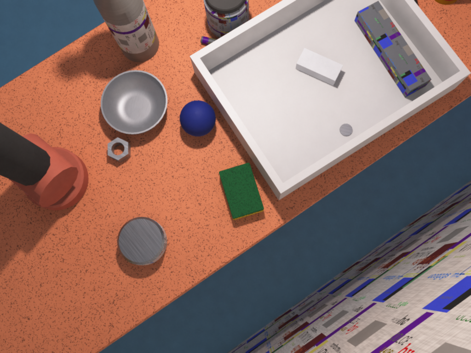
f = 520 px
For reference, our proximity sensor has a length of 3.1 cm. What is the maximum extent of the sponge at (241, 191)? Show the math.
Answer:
Distance ≈ 94.5 cm
Edge pixels: (234, 166), (248, 215)
Size in pixels = sqrt((248 - 234)^2 + (215 - 166)^2) = 51 px
Real size = distance * size in pixels / focal length = 94.5 * 51 / 520 = 9.3 cm
